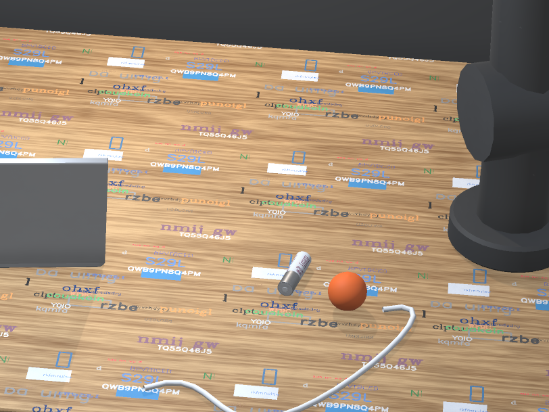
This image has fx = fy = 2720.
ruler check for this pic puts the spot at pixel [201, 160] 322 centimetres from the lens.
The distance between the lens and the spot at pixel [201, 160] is 322 centimetres.
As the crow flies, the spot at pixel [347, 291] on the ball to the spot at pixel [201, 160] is 35 centimetres.
